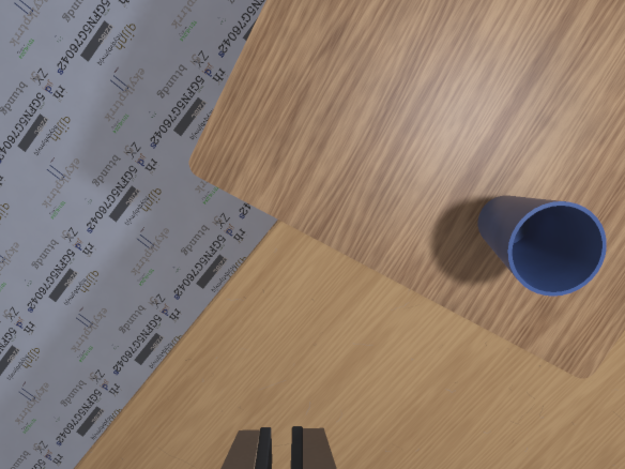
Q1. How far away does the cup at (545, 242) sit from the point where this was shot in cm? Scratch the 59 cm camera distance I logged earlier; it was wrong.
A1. Roughly 44.7 cm from the viewpoint.

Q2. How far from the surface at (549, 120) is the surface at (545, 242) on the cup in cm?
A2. Roughly 11.1 cm.

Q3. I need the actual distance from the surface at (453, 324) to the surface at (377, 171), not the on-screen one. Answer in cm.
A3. About 16.9 cm, straight-line.

